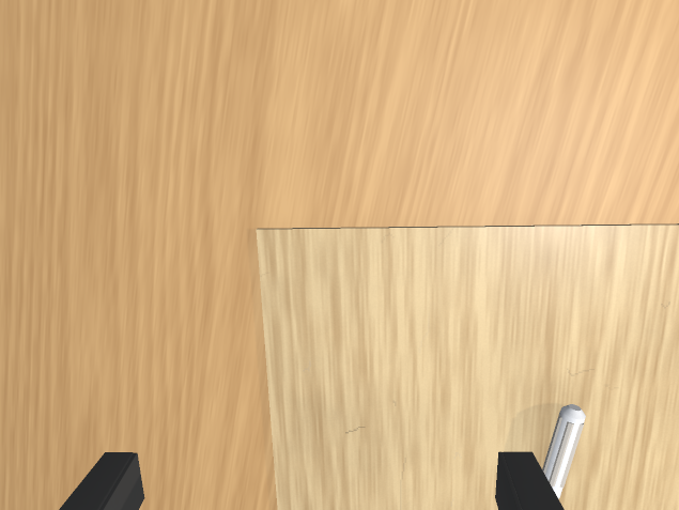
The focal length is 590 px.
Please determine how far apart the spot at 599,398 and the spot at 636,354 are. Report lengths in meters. 0.026 metres
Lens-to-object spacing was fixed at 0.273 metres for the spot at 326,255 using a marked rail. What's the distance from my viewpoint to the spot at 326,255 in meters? 0.273 metres
